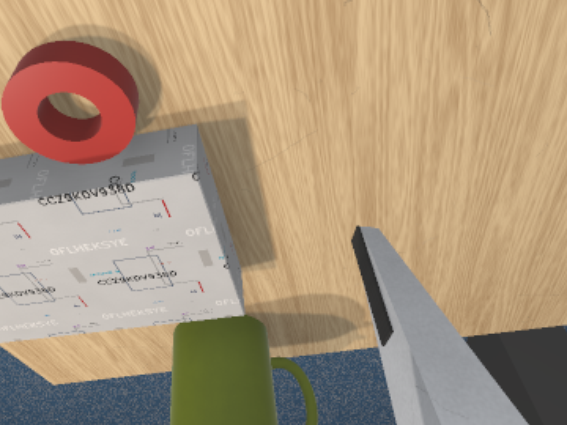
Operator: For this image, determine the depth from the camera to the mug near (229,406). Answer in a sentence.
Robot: I'd estimate 370 mm.
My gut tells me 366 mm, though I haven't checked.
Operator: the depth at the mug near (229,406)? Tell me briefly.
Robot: Close to 370 mm.
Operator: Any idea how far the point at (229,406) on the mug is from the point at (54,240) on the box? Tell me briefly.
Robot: Roughly 201 mm in a straight line.
